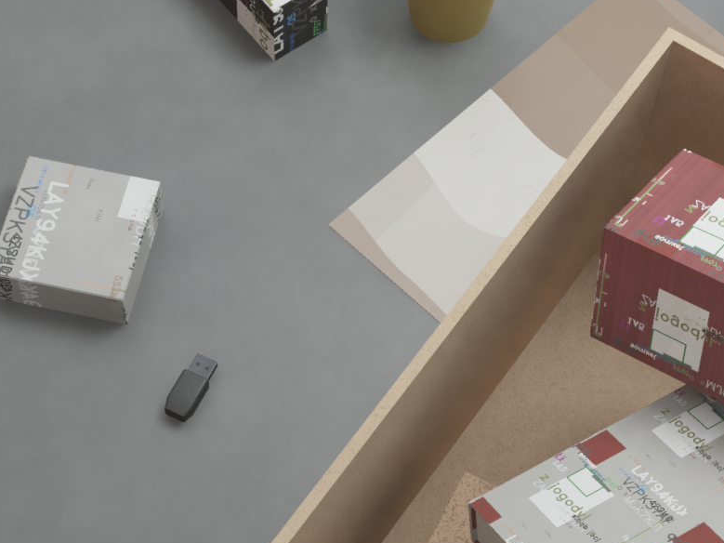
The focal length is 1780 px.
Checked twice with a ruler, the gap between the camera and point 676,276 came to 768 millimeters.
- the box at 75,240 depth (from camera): 941 millimeters
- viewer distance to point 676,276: 768 millimeters
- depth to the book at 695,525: 755 millimeters
